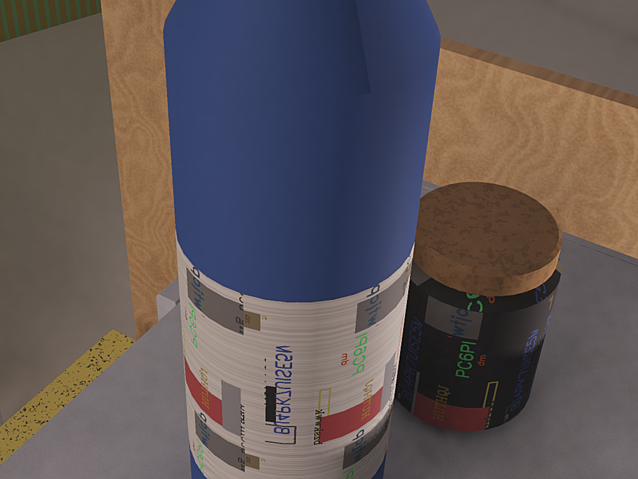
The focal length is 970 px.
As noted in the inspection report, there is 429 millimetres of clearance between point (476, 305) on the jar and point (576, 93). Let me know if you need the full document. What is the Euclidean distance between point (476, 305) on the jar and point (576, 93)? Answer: 429 millimetres
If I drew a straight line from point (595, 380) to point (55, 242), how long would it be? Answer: approx. 2511 millimetres
